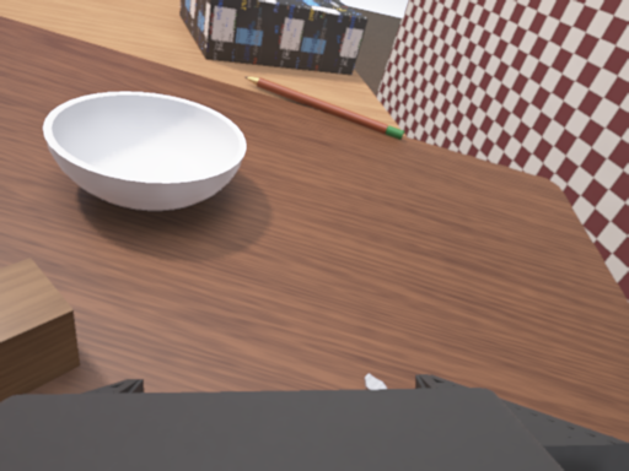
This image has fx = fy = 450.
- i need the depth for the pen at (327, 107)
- Roughly 15 in.
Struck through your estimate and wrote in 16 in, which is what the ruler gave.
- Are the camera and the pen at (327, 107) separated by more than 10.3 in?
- yes
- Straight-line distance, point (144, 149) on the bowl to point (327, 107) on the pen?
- Straight line: 7.3 in.
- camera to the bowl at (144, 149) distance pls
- The depth is 10.9 in.
